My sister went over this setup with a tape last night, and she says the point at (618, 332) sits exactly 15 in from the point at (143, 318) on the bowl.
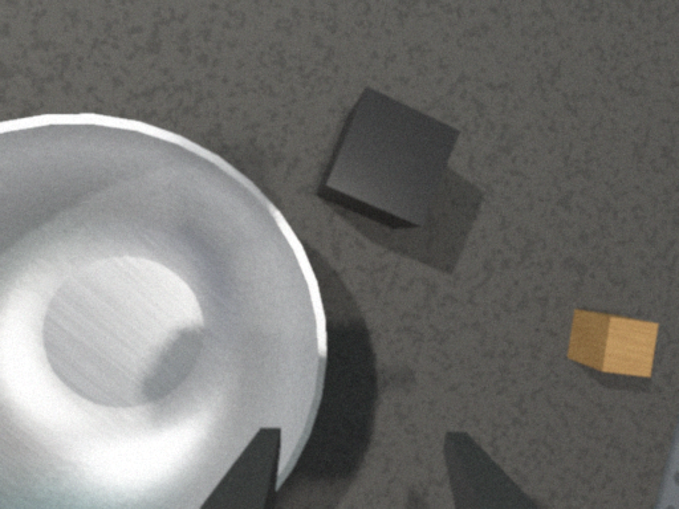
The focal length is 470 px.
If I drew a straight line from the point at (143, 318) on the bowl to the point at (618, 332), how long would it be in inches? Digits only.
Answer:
15
